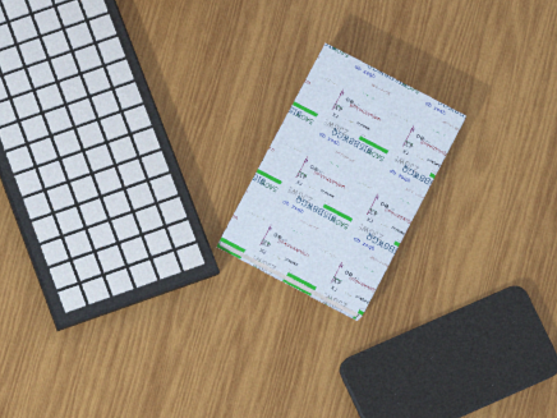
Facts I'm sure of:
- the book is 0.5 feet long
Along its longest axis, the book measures 0.5 feet.
